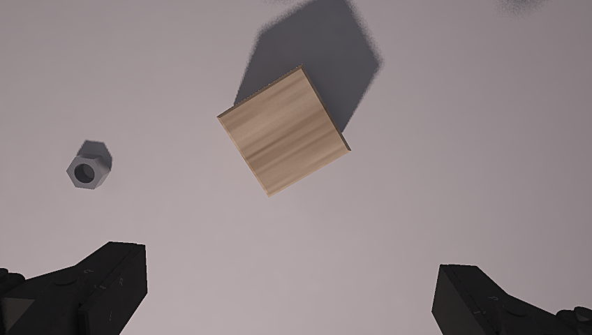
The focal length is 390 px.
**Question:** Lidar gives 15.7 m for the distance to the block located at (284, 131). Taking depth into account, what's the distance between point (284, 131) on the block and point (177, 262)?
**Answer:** around 11 centimeters

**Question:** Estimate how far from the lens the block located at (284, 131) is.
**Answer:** Roughly 15.7 centimeters. The 15.7 m figure must have the wrong number or unit.

